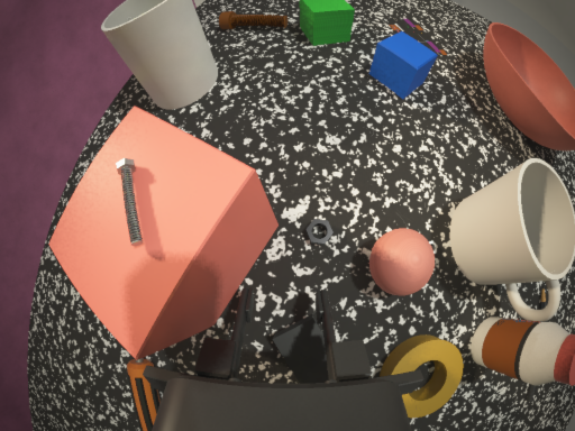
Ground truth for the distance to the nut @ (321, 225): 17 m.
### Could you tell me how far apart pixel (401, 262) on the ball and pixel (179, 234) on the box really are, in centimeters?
Approximately 11.1 cm.

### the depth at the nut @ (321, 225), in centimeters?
About 16.8 cm, going by the photo. Is 17 m a typo?

